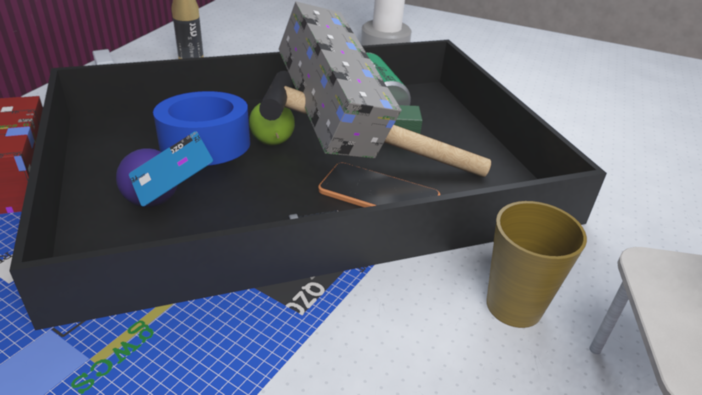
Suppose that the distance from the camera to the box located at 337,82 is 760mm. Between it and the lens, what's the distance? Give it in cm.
76 centimeters

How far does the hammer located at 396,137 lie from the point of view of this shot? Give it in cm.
86.7 centimeters

